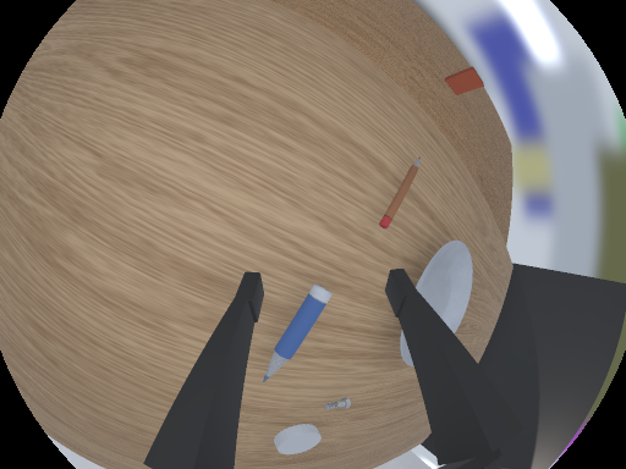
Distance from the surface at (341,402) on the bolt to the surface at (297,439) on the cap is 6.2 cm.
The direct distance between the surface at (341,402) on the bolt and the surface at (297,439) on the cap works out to 6.2 cm.
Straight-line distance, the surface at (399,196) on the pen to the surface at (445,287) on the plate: 14.2 cm.
